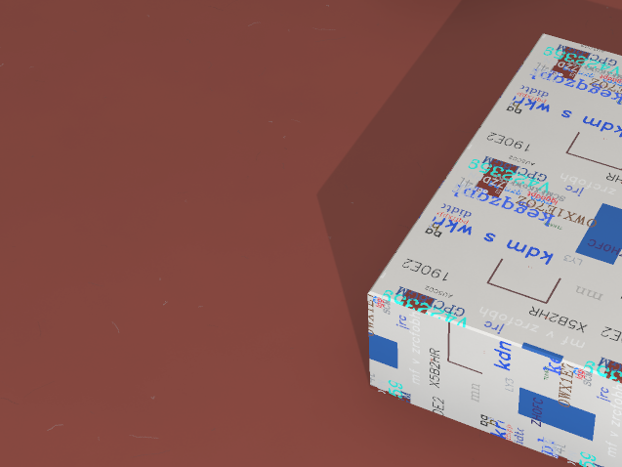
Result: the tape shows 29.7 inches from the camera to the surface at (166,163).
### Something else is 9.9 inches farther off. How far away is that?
That comes to 39.6 inches.

